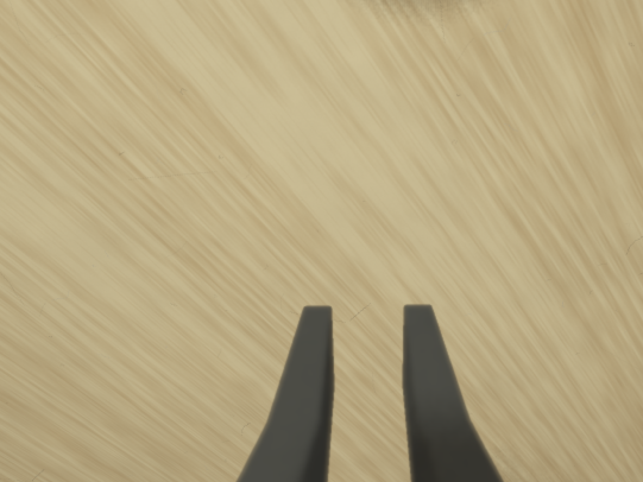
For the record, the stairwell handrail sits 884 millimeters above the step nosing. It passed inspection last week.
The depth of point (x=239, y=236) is 331 millimeters.
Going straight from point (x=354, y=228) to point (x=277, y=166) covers 50 millimeters.
